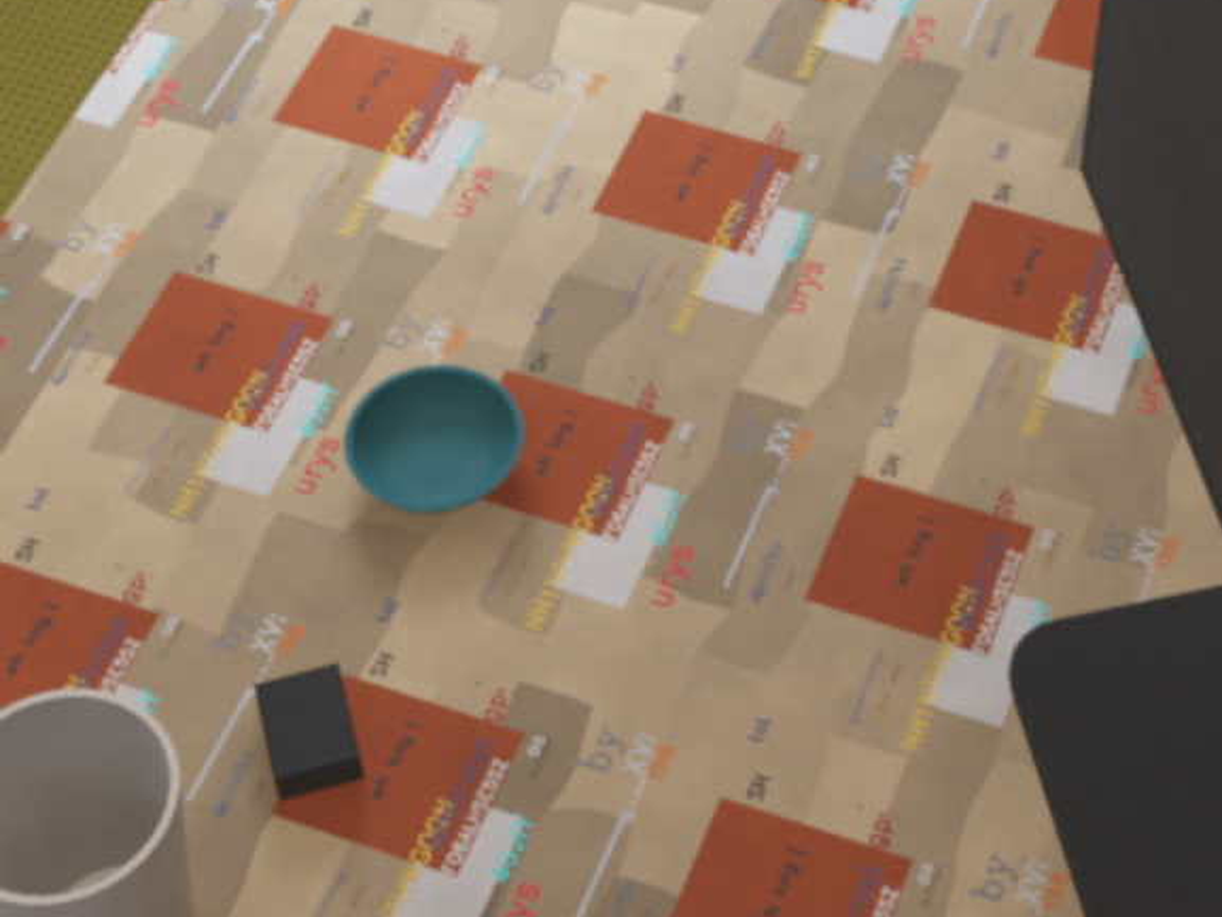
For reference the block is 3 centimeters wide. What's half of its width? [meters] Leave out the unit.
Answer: 0.015
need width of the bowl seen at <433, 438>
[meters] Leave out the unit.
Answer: 0.068
